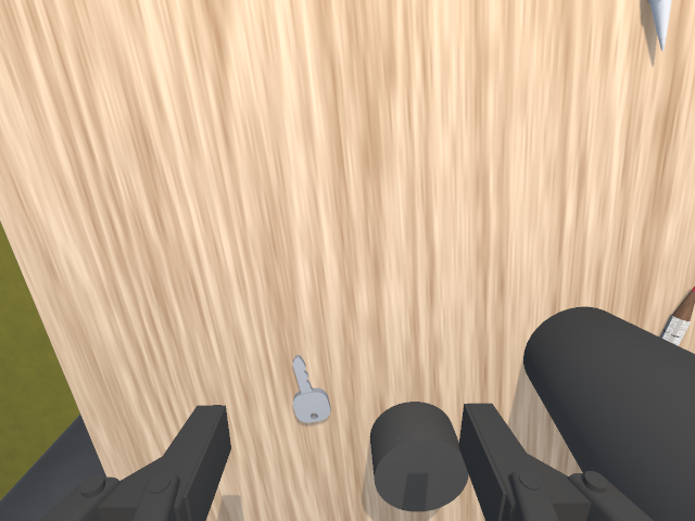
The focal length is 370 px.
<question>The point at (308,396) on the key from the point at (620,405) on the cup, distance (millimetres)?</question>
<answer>133 mm</answer>
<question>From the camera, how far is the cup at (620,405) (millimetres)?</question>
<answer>126 mm</answer>
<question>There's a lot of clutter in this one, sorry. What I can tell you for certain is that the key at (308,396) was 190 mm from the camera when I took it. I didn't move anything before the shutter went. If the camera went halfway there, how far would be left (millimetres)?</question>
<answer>95 mm</answer>
